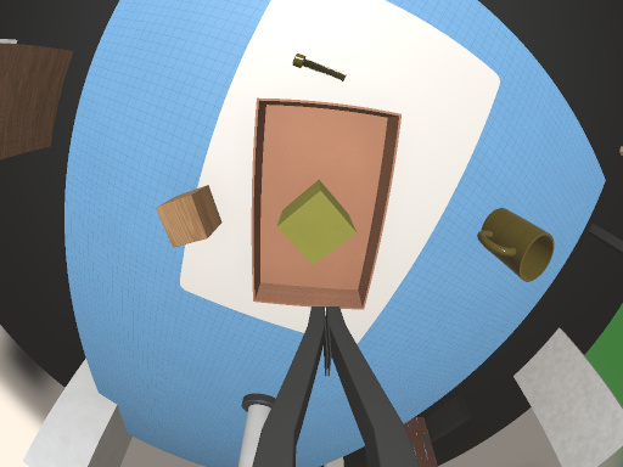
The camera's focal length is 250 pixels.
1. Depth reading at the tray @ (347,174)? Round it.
28 centimetres
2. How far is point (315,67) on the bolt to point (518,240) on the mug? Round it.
31 centimetres
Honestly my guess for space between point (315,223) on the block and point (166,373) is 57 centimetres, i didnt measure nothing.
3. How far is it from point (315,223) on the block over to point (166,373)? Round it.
53 centimetres
